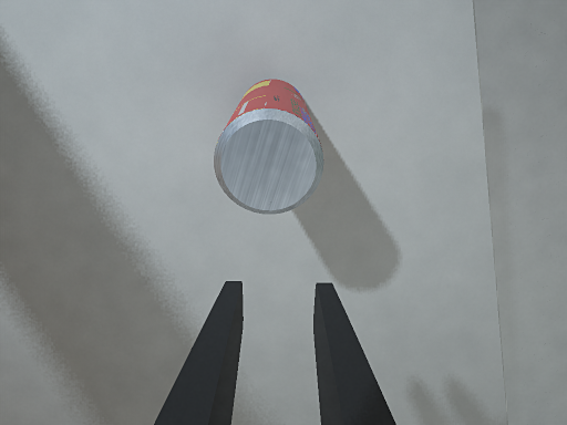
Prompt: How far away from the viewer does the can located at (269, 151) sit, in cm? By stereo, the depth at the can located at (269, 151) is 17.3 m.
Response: Roughly 17.3 cm. The 17.3 m figure must have the wrong number or unit.

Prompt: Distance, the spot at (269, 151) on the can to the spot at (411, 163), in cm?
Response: Somewhere around 18.4 cm.

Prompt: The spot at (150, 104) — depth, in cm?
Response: 29.4 cm.

